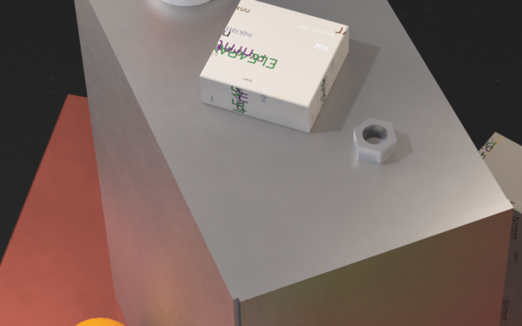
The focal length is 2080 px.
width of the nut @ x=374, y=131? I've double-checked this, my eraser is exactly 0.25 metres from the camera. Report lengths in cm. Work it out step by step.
Depth ≈ 136.2 cm
Endpoints: (353, 140), (396, 140)
Size in the image = 396 - 353 = 43 px
True size = depth * size in the image / focal length = 136.2 * 43 / 2080 = 2.8 cm
